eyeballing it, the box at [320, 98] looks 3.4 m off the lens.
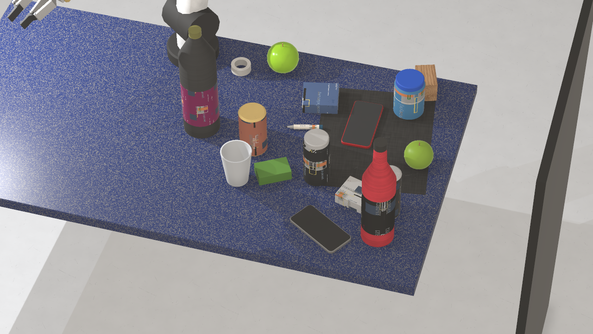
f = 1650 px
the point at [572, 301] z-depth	4.64 m
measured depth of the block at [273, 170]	3.87 m
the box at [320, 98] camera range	4.03 m
